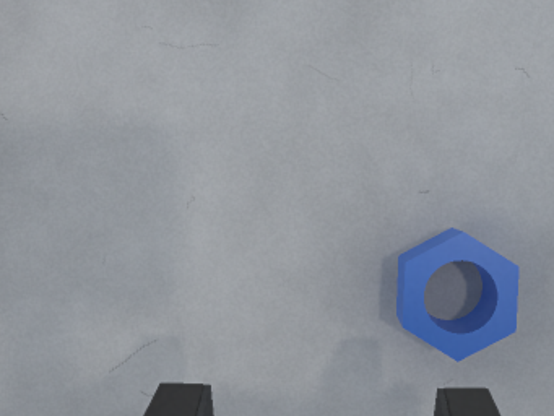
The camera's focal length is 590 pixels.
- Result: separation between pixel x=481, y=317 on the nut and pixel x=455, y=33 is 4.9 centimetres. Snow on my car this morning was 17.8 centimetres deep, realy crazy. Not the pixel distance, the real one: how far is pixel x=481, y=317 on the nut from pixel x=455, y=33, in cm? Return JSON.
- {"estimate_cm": 4.9}
